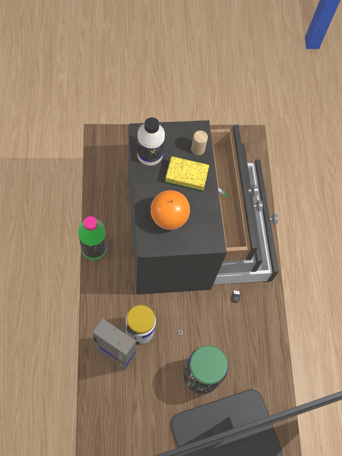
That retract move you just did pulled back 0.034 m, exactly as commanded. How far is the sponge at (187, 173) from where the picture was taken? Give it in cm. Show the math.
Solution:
True size: about 8.4 cm
Edges: (167, 169), (206, 178)
Size in the image = sqrt((206 - 167)^2 + (178 - 169)^2) = 40 px
Focal length: about 610 px
Distance from the camera = focal length * true size / size in the image = 610 * 8.4 / 40 = 128.1 cm
